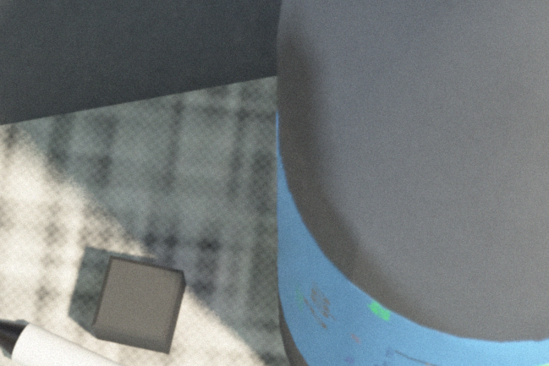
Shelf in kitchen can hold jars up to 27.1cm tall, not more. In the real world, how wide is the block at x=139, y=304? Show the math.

Depth ≈ 43.6 cm
Endpoints: (99, 295), (179, 313)
Apparent size = √((179 - 99)² + (313 - 295)²) = 82 px
Focal length ≈ 1880 px
True size = depth × apparent size / focal length = 43.6 × 82 / 1880 = 1.9 cm
